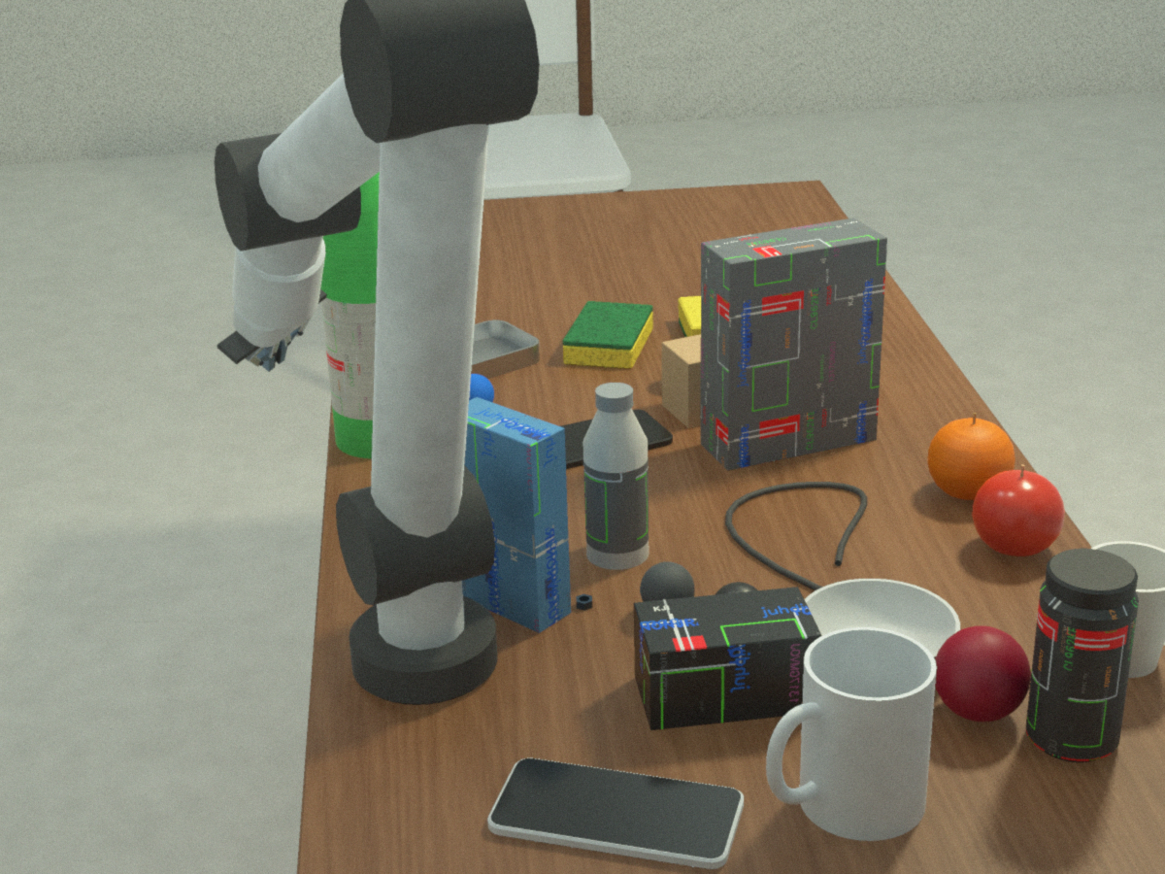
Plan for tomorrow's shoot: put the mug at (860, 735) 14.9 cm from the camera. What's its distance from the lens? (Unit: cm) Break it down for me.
Real size ≈ 10.1 cm
Opposite edges: (775, 727), (930, 739)
Size in the image = sqrt((930 - 775)^2 + (739 - 727)^2) = 155 px
Focal length ≈ 1710 px
Distance from the camera = focal length * real size / size in the image = 1710 * 10.1 / 155 = 111.4 cm
